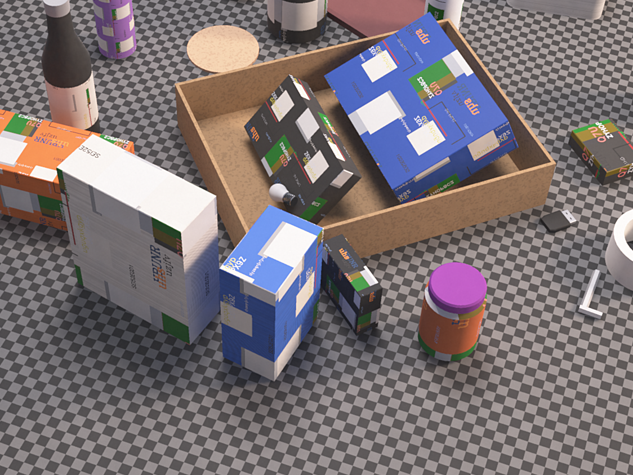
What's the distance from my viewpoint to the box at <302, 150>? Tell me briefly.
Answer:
Looks like 1.46 m.
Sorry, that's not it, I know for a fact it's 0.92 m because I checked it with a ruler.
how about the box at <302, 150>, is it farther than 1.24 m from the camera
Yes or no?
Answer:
No
